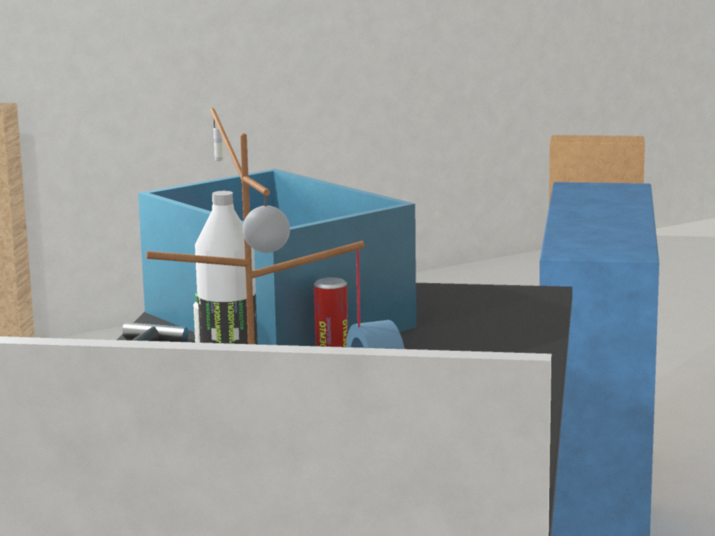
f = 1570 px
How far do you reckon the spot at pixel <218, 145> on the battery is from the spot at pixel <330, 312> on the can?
Straight line: 0.46 metres.
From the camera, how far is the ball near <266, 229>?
Depth: 1.87 metres.
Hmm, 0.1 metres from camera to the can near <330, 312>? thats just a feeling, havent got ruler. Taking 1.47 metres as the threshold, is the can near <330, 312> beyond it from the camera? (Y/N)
Y
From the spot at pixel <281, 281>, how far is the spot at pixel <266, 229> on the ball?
About 0.64 metres, straight-line.
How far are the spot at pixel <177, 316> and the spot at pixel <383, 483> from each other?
I'd say 1.29 metres.
